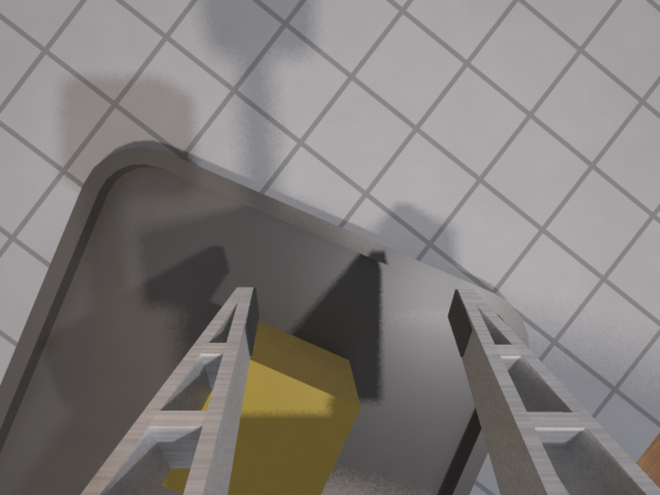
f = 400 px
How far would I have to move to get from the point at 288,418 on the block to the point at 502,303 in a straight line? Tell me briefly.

Straight line: 0.108 m.

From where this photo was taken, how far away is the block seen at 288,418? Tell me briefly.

It's roughly 0.135 m from the lens.

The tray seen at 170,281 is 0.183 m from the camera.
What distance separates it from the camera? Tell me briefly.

Using the given value, 0.183 m.

